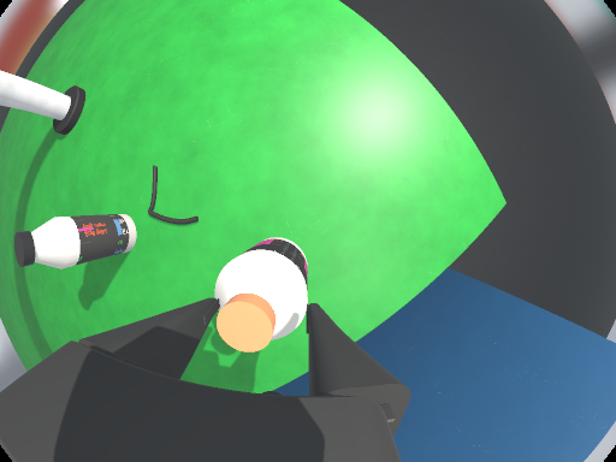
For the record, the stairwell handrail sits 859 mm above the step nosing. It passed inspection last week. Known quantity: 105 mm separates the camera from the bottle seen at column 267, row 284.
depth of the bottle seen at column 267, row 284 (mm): 105
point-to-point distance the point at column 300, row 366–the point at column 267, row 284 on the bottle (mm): 147
